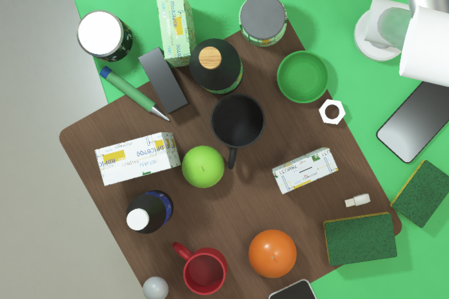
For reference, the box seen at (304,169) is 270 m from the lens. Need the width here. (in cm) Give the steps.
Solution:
270 m can't be right, so I'll go by the picture.
Depth ≈ 144.3 cm
Endpoints: (299, 157), (310, 182)
Span in pixels = √((310 - 299)² + (182 - 157)²) = 27 px
Focal length ≈ 950 px
Actual span = depth × span in pixels / focal length = 144.3 × 27 / 950 = 4.1 cm
